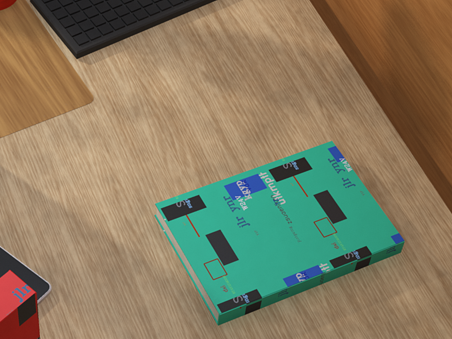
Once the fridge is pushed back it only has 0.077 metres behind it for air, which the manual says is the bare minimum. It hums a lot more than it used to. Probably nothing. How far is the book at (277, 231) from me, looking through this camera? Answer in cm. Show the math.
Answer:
Actual size: about 25.1 cm
Edges: (183, 265), (369, 191)
Size in the image = sqrt((369 - 183)^2 + (265 - 191)^2) = 200 px
Focal length: about 1160 px
Depth = focal length * actual size / size in the image = 1160 * 25.1 / 200 = 145.6 cm
